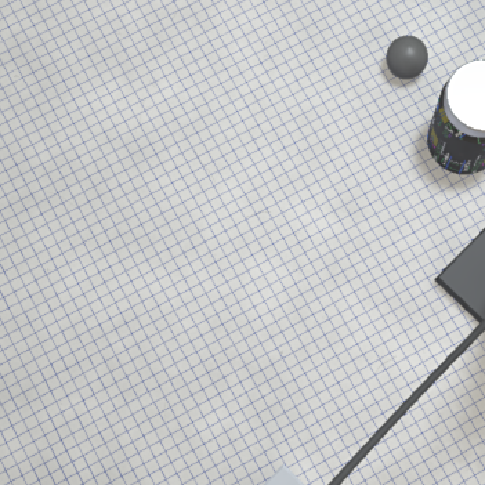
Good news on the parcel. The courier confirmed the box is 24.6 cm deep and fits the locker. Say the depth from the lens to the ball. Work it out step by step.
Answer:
Actual size ~ 3.8 cm
Edges: (392, 72), (422, 42)
Apparent size = sqrt((422 - 392)**2 + (72 - 42)**2) = 42 px
Focal length ~ 780 px
Depth = focal length * actual size / apparent size = 780 * 3.8 / 42 = 70.6 cm
